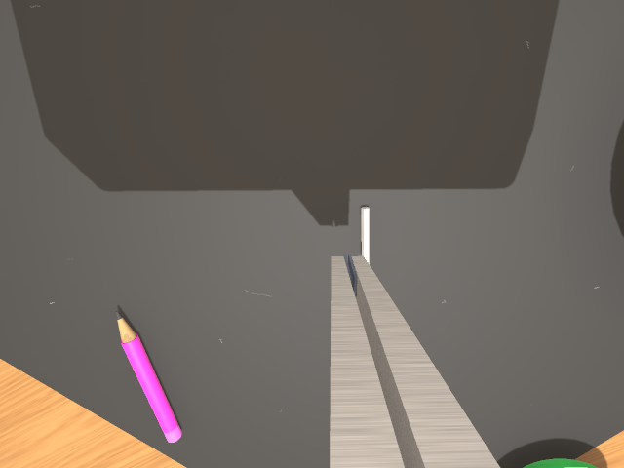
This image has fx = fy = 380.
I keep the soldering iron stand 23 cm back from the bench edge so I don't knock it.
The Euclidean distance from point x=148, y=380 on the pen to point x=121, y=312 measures 4.1 cm.
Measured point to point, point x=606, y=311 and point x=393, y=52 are 17.8 cm apart.
